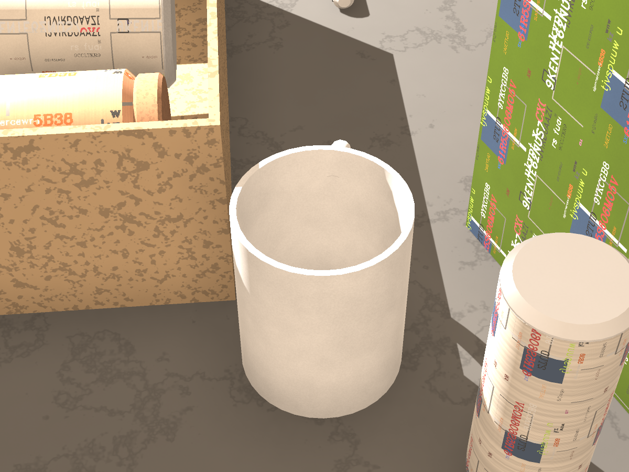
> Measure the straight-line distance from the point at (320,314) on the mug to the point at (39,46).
roughly 24.3 cm
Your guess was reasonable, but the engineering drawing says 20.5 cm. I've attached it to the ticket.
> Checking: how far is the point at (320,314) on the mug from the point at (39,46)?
20.5 cm
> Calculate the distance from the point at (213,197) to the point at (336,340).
roughly 8 cm
